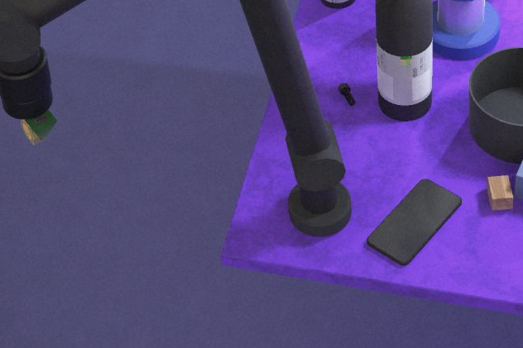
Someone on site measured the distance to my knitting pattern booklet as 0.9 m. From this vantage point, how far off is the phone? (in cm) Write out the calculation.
Physical span ≈ 7.3 cm
Edges: (397, 206), (432, 237)
Span in pixels = √((432 − 397)² + (237 − 206)²) = 47 px
Focal length ≈ 1270 px
Distance from the camera = focal length × physical span / span in pixels = 1270 × 7.3 / 47 = 197.3 cm
